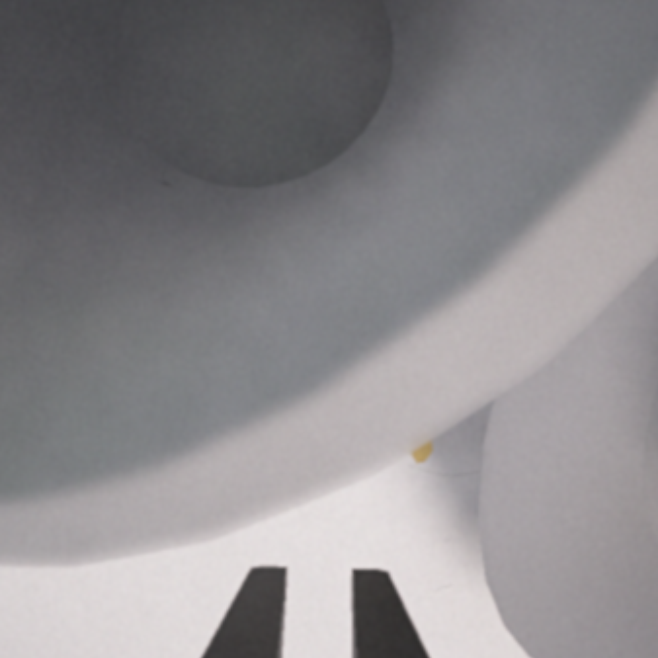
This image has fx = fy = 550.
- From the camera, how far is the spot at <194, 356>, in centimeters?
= 2.4
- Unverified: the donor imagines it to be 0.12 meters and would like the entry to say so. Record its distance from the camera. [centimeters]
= 2.4
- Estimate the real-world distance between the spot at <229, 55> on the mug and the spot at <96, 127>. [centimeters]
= 3.3
